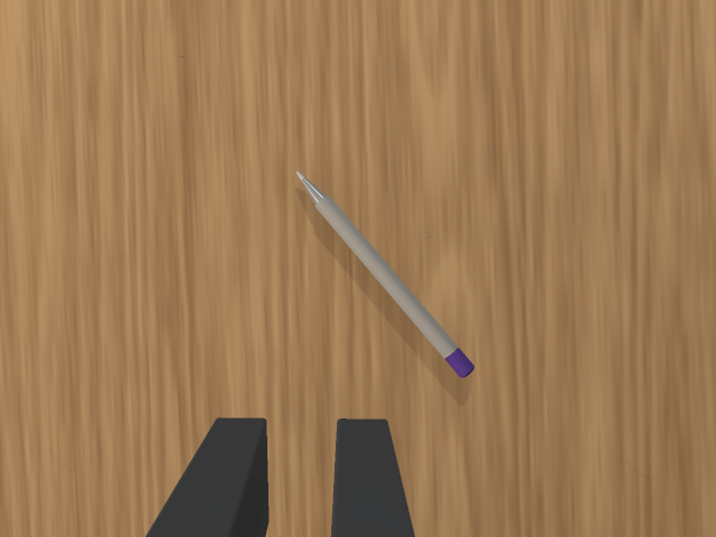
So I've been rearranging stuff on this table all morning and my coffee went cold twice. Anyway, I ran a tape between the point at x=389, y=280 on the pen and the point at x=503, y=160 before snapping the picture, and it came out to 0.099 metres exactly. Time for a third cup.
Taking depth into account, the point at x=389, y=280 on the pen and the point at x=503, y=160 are 0.099 metres apart.
